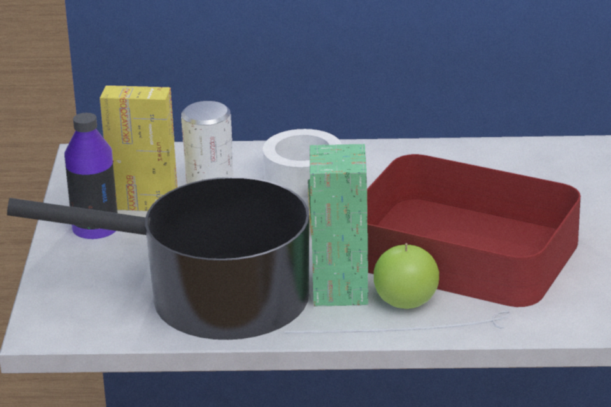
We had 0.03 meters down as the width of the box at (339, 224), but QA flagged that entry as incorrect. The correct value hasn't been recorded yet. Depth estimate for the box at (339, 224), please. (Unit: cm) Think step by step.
Actual size ≈ 6.7 cm
Endpoints: (311, 225), (367, 224)
Size in the image = √((367 - 311)² + (225 - 224)²) = 56 px
Focal length ≈ 1810 px
Depth = focal length · actual size / size in the image = 1810 · 6.7 / 56 = 216.6 cm
